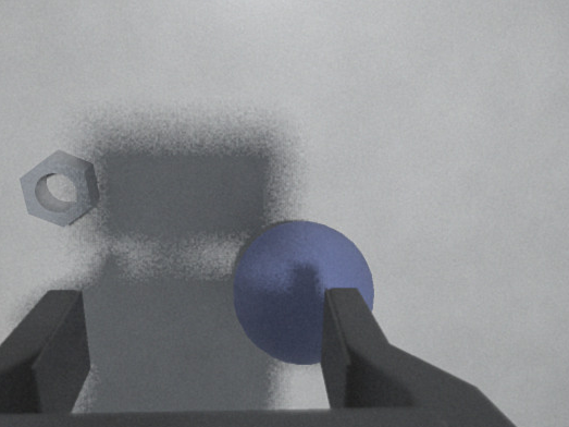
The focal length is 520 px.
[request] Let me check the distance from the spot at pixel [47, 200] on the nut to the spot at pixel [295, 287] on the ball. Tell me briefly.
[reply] About 11 centimetres.
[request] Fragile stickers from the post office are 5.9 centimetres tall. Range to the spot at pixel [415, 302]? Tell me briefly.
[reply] Somewhere near 25.3 centimetres.
